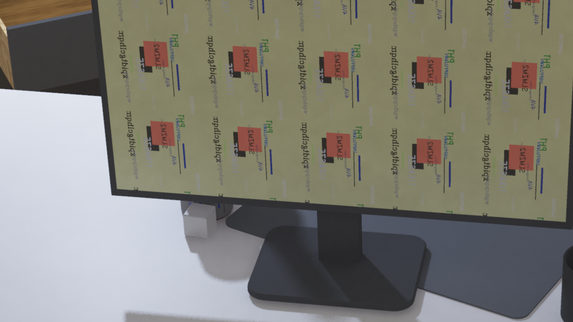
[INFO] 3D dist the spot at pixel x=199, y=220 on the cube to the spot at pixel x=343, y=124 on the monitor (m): 0.3
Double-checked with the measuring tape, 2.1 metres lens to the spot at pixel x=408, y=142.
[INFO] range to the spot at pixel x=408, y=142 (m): 2.1
